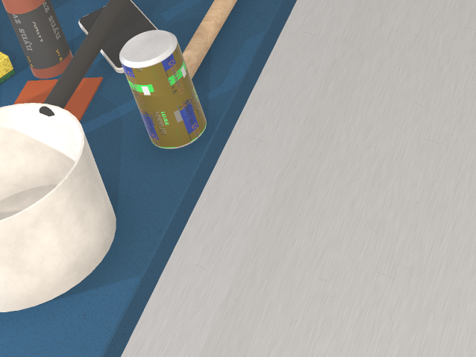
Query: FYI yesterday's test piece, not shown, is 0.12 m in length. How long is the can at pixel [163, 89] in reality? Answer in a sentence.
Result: It's about 0.13 m long.
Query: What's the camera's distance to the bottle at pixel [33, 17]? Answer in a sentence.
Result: It's roughly 1.88 m from the lens.
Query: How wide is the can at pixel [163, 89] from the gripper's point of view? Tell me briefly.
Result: 0.06 m or so.
